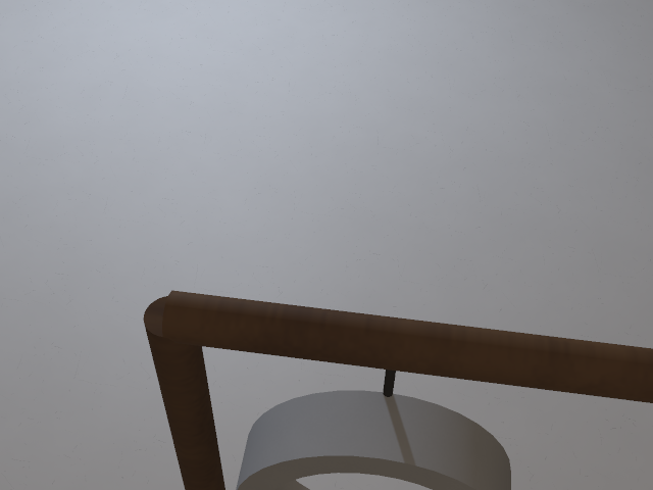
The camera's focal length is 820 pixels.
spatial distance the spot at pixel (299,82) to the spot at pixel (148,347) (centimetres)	46.2
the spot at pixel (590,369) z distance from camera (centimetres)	23.6
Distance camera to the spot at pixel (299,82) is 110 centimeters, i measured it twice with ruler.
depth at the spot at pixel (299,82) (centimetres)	110
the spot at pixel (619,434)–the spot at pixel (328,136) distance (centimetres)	49.3
